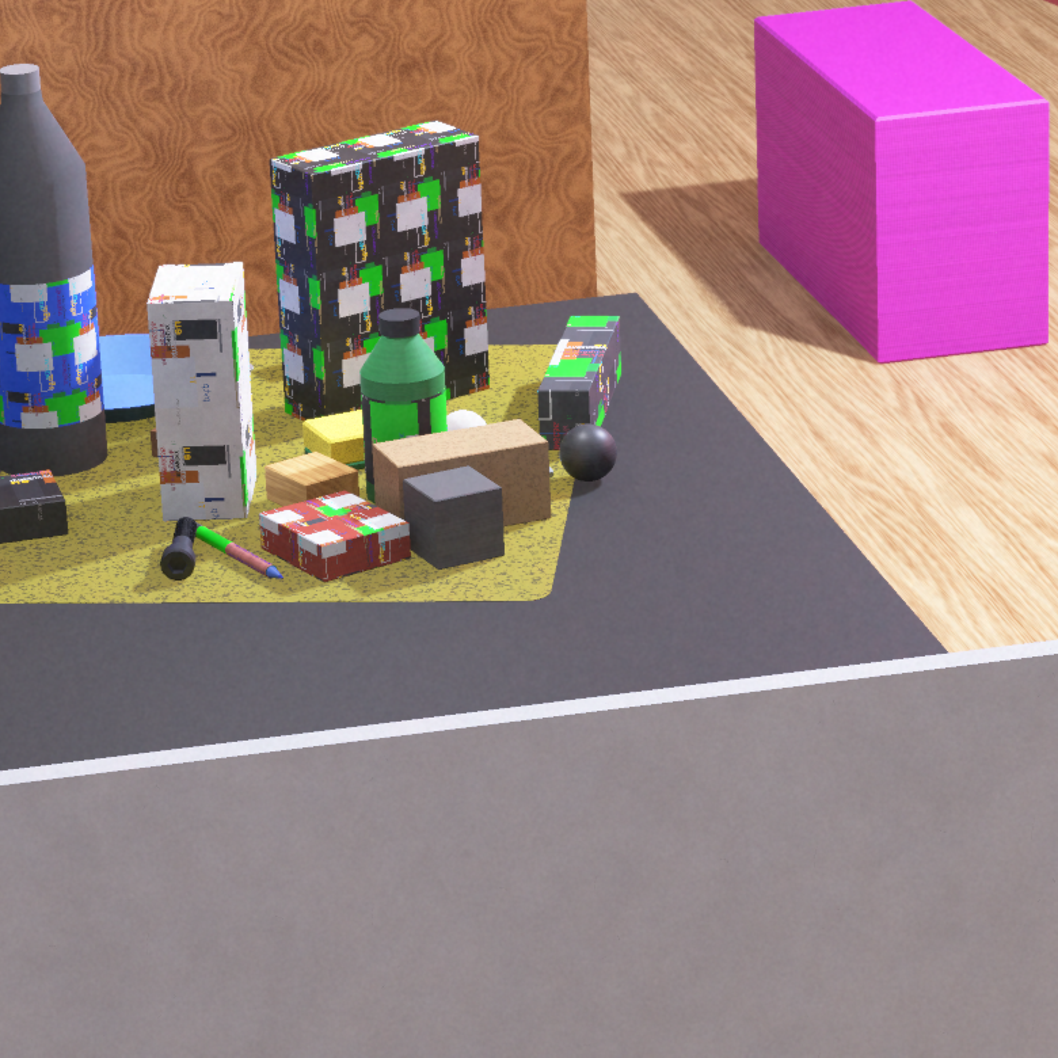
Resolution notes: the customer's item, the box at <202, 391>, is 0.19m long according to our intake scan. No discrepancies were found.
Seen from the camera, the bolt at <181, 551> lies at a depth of 3.17m.
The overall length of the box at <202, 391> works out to 0.19m.
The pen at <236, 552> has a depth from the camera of 3.21m.
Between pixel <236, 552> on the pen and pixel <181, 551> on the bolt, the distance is 0.05m.
